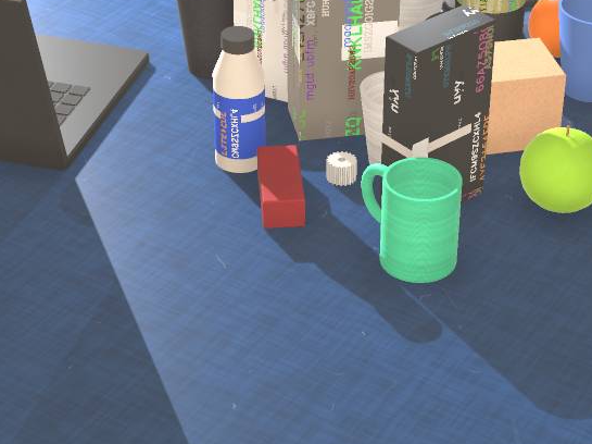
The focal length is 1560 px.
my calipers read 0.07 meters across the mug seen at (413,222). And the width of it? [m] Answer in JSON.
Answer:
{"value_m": 0.07}
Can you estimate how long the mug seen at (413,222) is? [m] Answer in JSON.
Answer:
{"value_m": 0.1}
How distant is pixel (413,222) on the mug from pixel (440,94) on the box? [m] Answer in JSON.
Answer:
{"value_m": 0.12}
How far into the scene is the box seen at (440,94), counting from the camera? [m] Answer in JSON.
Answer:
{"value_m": 1.33}
